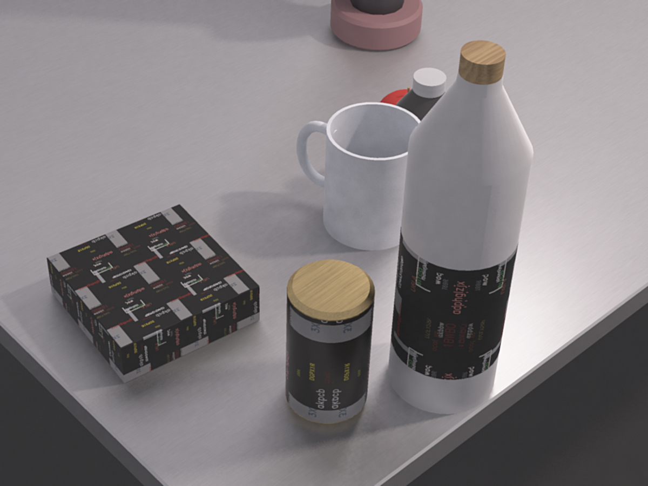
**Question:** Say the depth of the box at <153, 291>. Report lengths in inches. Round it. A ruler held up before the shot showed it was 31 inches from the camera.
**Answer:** 31 inches

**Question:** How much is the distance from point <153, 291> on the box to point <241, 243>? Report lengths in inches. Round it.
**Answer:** 4 inches

